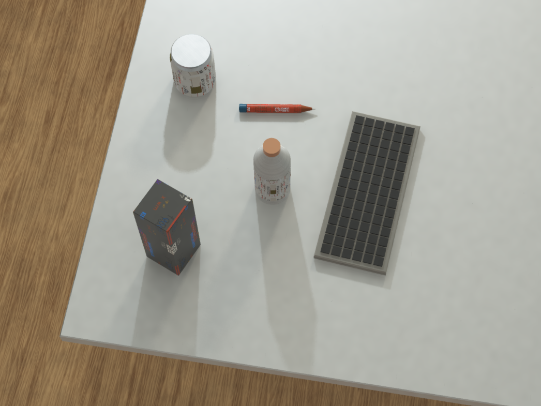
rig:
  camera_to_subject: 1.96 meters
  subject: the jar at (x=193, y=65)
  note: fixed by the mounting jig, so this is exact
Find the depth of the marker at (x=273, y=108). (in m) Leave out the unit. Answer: 2.02
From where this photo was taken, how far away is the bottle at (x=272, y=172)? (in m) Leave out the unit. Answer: 1.85
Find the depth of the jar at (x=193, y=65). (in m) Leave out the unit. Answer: 1.96
